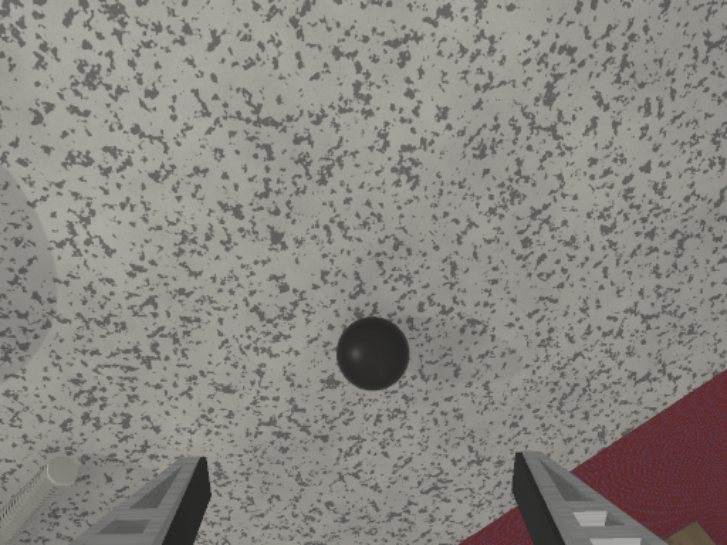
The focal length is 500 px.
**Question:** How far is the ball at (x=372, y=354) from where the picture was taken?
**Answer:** 21.1cm.

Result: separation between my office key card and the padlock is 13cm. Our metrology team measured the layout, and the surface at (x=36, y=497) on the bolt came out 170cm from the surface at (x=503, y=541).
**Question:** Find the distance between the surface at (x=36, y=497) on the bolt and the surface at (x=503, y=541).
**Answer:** 170cm.

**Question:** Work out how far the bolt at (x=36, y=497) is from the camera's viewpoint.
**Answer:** 24.7cm.

